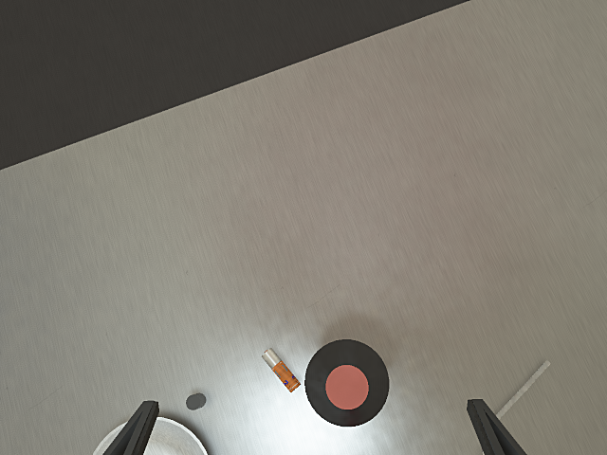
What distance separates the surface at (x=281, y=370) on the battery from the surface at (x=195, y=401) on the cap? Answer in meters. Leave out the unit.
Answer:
0.094
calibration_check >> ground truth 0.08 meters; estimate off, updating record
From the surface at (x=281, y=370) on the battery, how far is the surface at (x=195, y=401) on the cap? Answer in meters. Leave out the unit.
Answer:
0.08
